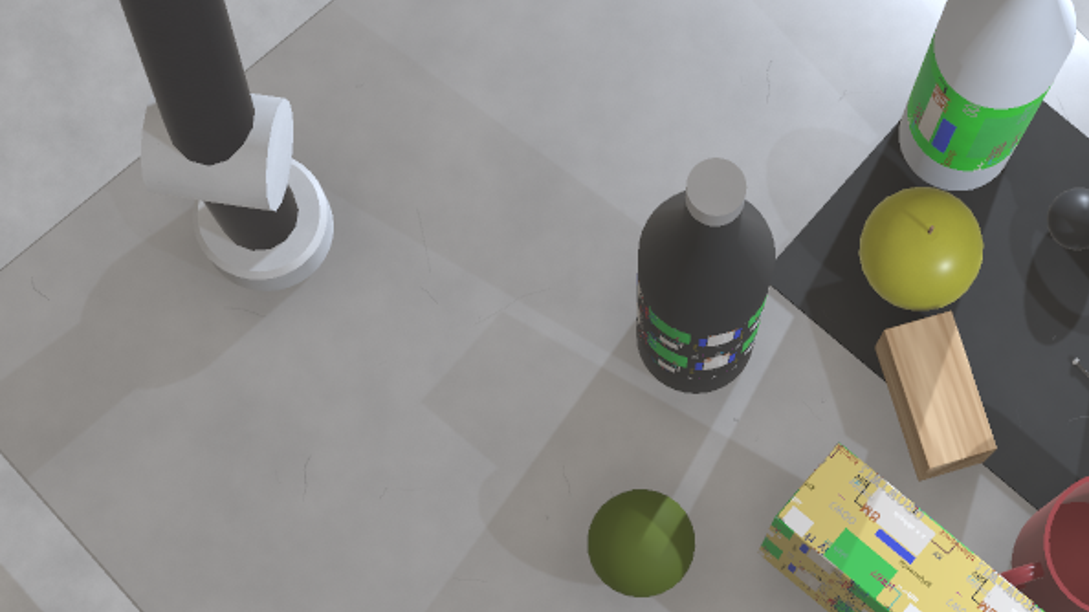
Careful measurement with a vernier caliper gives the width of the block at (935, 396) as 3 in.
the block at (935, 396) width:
3 in.
